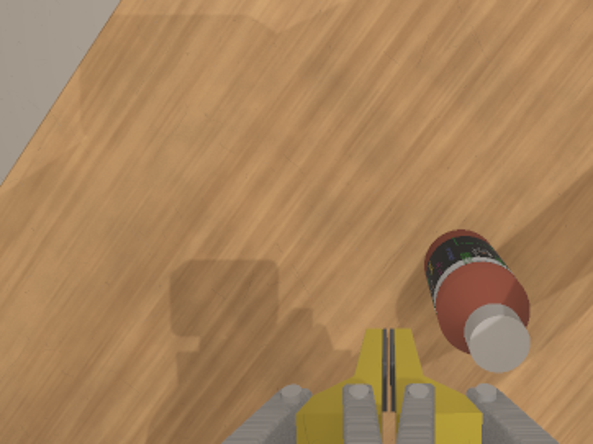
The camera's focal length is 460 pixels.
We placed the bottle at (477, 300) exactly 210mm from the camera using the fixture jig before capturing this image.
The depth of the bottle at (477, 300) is 210mm.
